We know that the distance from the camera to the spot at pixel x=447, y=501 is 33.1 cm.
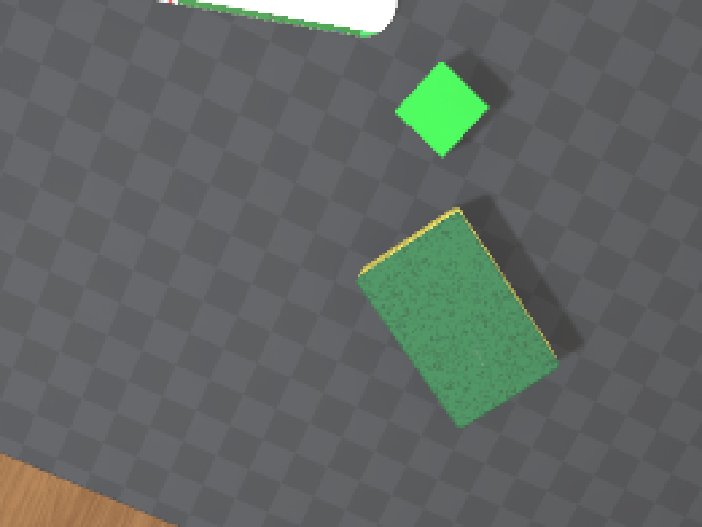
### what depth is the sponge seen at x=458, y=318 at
29.4 cm from the camera.

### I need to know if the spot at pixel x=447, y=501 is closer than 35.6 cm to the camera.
yes

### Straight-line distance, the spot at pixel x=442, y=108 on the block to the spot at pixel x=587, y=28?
Straight line: 6.6 cm.

